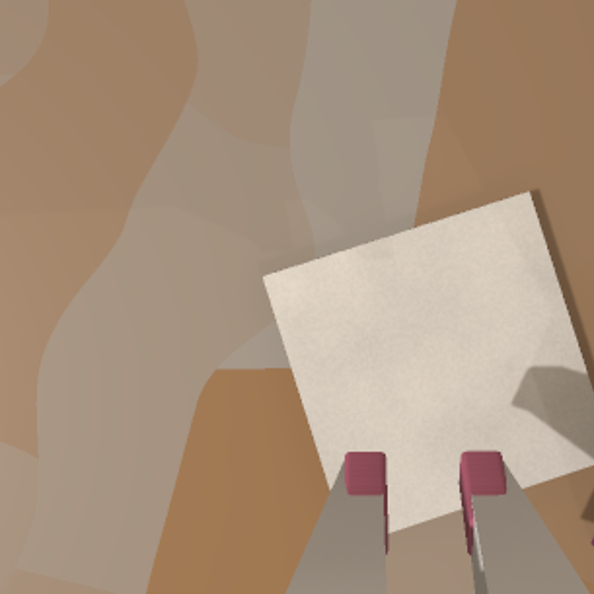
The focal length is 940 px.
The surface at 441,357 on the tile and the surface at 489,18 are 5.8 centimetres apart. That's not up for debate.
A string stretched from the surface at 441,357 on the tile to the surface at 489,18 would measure 5.8 centimetres.
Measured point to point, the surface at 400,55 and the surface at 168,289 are 5.5 centimetres apart.
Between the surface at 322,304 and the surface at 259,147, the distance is 2.8 centimetres.
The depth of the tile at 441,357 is 15.7 centimetres.
